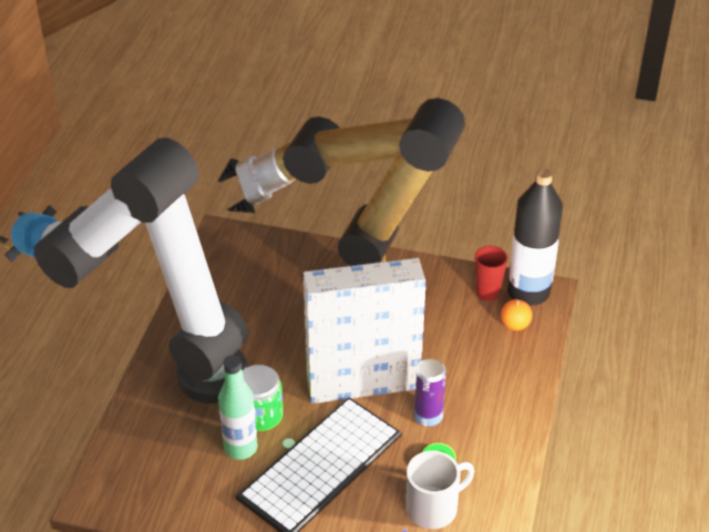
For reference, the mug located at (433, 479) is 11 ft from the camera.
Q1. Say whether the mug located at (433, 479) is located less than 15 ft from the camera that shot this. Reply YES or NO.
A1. YES.

